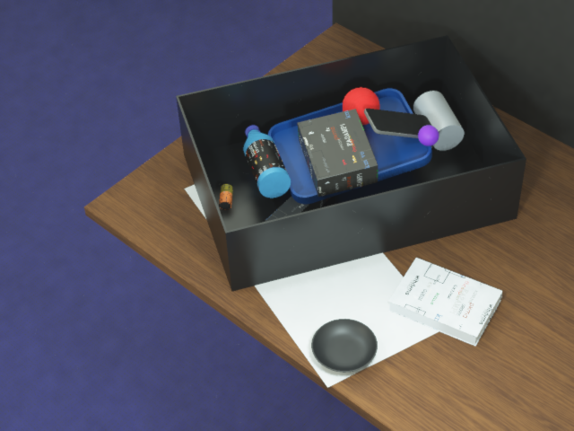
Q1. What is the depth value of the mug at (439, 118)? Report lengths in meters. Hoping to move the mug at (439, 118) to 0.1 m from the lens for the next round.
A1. 2.46

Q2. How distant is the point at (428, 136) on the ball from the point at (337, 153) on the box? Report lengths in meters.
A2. 0.19

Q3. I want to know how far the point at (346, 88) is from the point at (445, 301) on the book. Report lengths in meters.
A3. 0.57

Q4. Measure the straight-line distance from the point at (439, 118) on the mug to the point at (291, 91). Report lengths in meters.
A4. 0.32

